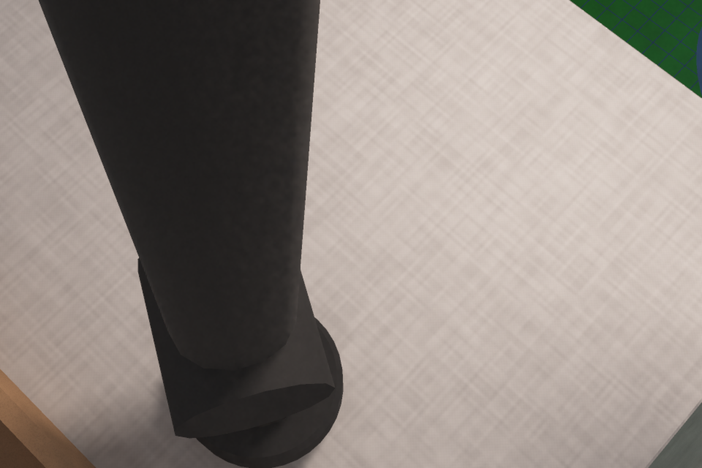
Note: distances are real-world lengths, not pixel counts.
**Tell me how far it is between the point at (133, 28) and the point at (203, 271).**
~0.15 m

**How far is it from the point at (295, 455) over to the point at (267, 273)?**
~0.315 m

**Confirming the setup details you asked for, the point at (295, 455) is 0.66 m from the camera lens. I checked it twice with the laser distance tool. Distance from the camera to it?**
0.66 m

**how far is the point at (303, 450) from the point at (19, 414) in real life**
~0.196 m

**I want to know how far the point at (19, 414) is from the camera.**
~0.621 m

